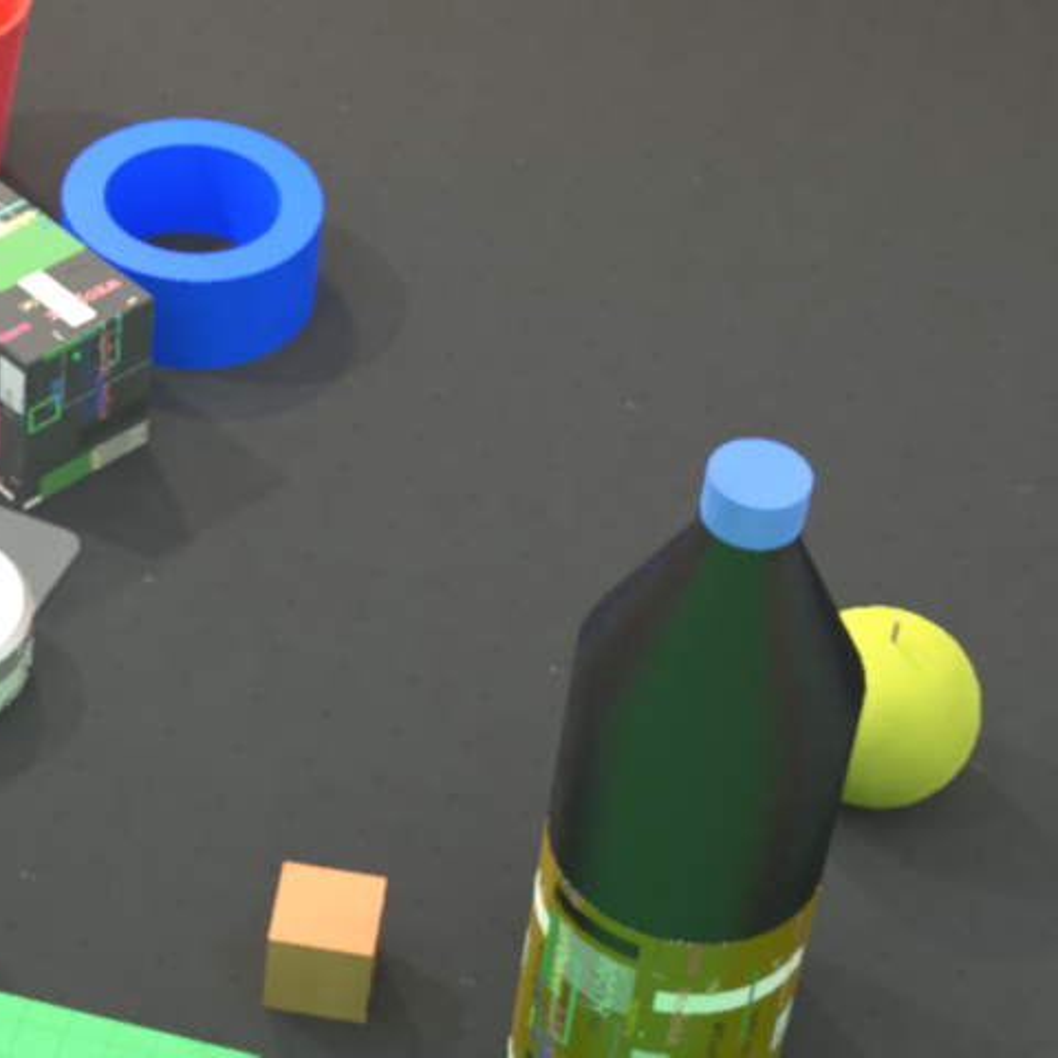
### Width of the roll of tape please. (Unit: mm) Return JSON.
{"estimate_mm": 99}

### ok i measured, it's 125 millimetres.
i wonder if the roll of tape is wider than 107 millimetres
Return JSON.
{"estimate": true}

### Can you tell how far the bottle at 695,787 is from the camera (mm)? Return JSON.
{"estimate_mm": 1391}

